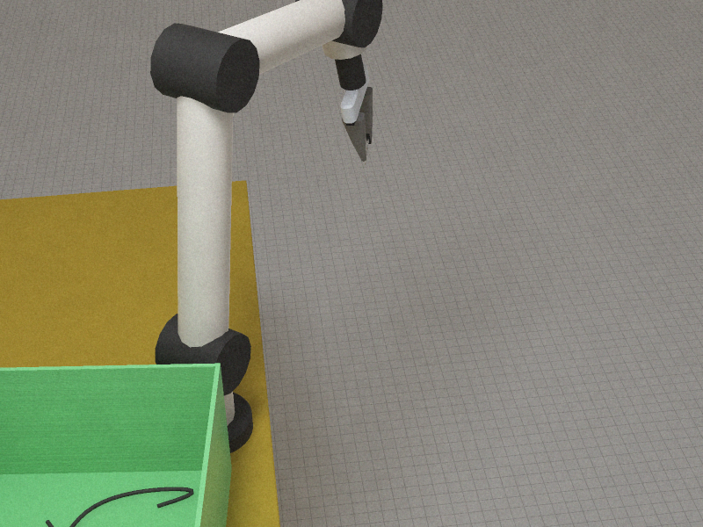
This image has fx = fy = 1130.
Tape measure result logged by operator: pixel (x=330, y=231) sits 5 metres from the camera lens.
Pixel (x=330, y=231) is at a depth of 5 metres.
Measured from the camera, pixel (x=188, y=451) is 2.39 metres away.
